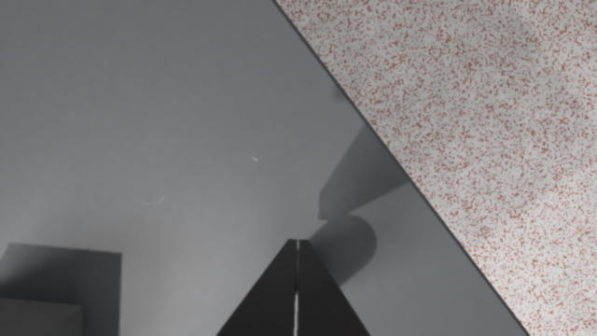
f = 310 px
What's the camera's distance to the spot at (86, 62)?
roughly 14.2 centimetres
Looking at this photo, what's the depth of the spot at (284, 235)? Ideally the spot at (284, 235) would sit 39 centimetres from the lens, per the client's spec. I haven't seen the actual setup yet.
roughly 14.9 centimetres
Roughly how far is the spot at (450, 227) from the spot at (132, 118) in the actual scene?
roughly 95 centimetres
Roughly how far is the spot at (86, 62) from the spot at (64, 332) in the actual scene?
roughly 12.5 centimetres
